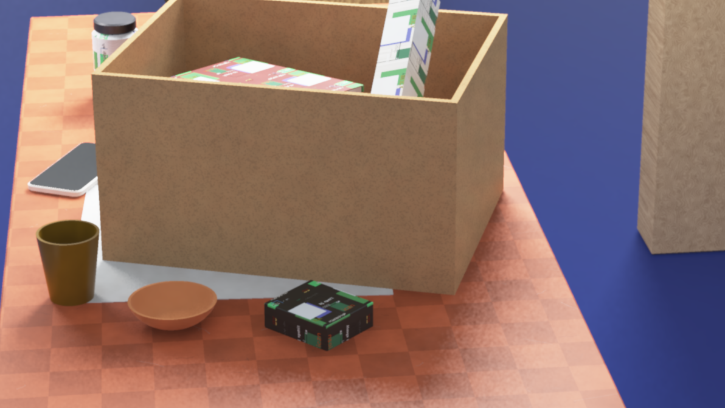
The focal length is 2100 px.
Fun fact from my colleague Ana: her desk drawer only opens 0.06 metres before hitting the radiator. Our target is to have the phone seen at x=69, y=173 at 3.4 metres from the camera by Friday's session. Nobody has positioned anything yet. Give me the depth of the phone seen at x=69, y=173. 2.55 metres
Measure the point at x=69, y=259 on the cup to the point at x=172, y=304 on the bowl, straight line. 0.12 metres
